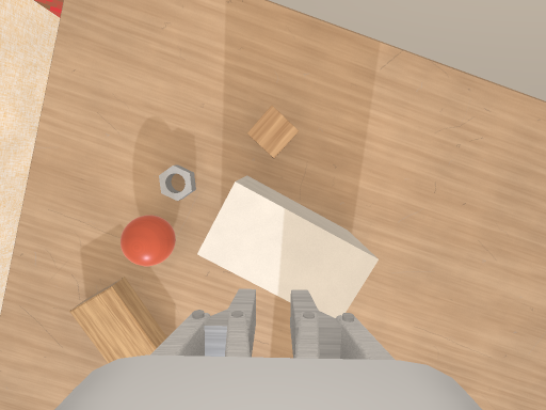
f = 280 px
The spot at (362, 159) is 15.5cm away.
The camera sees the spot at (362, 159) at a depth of 15.5cm.
